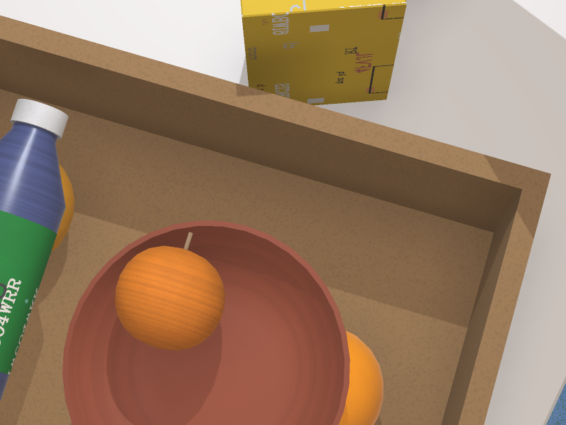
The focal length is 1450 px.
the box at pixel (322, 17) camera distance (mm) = 779
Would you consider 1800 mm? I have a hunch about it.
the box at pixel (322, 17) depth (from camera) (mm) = 779
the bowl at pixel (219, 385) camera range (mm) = 819
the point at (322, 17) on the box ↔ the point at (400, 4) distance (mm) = 42
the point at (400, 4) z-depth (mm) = 770
